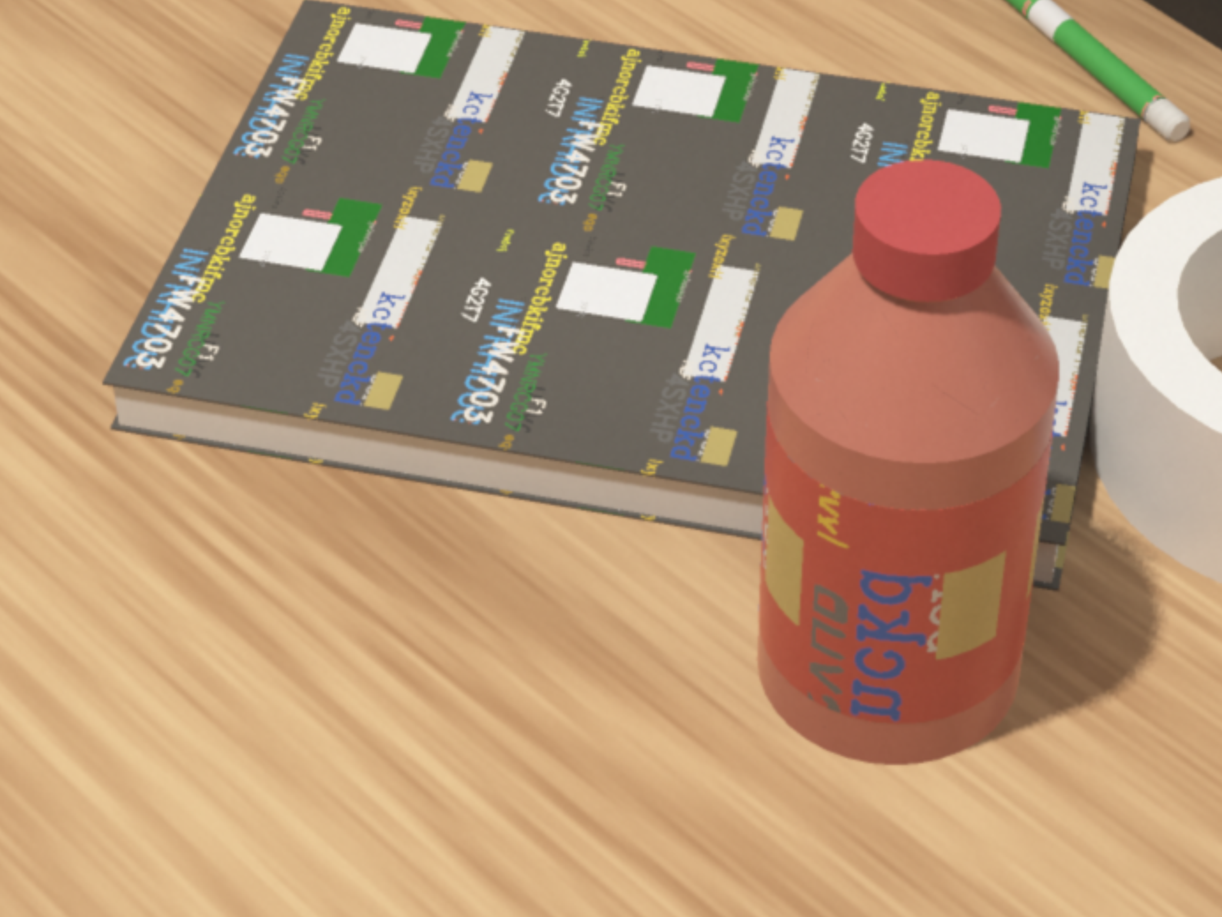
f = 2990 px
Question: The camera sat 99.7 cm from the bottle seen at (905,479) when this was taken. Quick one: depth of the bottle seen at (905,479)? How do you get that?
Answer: Distance from the camera = 99.7 cm (as stated)
So the depth is 99.7 cm.
